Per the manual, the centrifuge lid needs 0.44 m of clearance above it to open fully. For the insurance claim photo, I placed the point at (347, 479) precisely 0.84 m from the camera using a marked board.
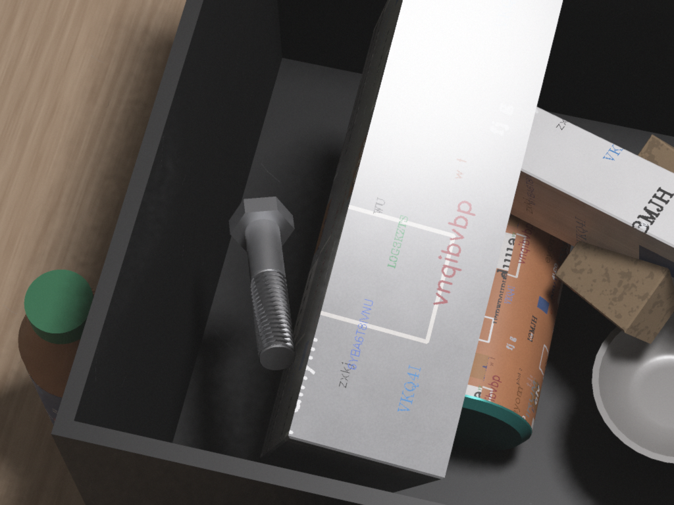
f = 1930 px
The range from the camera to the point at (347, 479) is 0.84 m.
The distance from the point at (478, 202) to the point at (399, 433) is 0.094 m.
